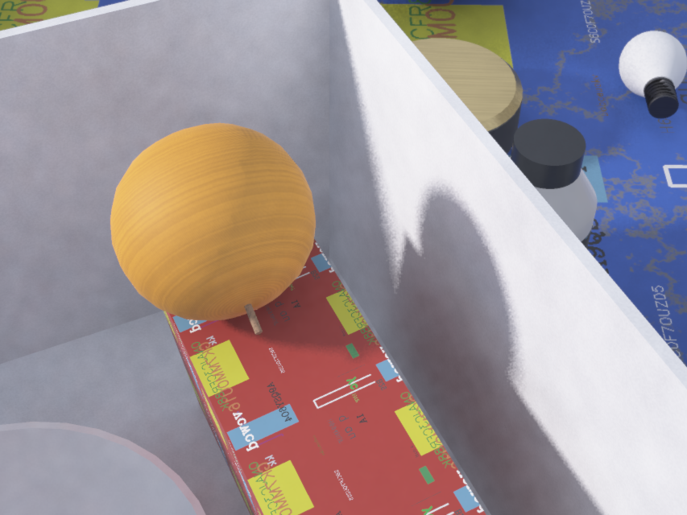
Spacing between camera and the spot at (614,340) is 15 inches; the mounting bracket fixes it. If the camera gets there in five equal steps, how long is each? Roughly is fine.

3 inches

